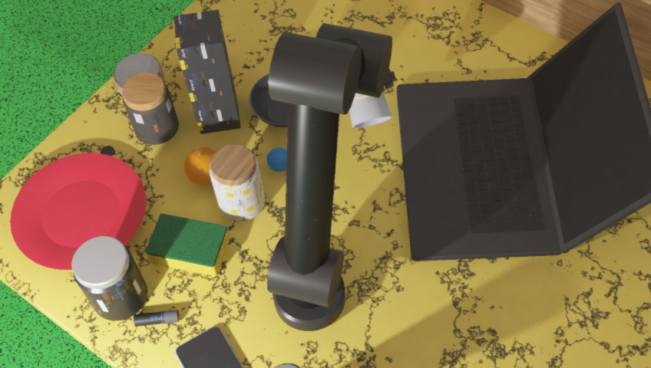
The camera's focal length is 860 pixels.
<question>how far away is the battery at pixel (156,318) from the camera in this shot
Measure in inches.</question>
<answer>50.3 inches.</answer>
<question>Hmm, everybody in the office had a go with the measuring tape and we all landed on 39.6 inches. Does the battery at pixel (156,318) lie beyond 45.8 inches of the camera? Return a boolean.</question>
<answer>False</answer>
